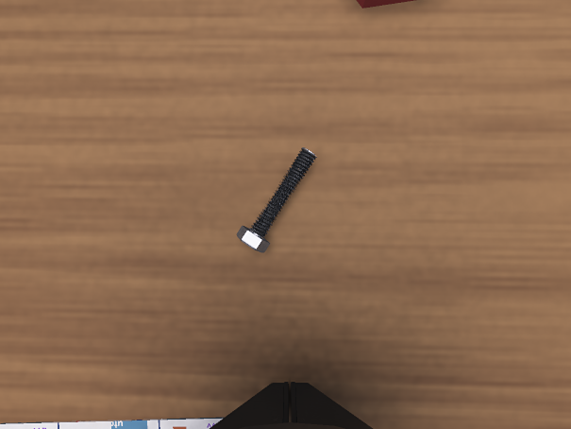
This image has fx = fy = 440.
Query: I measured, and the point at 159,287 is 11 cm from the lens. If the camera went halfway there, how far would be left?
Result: 5.5 cm.
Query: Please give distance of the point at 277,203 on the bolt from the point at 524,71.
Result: 6.9 cm.
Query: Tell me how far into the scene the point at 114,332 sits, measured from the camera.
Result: 11 cm.
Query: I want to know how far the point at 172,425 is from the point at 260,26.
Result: 10.2 cm.
